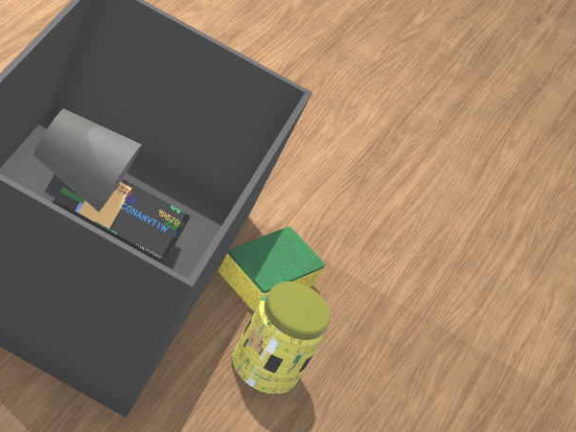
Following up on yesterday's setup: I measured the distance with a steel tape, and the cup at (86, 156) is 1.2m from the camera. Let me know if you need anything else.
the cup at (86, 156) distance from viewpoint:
1.2m
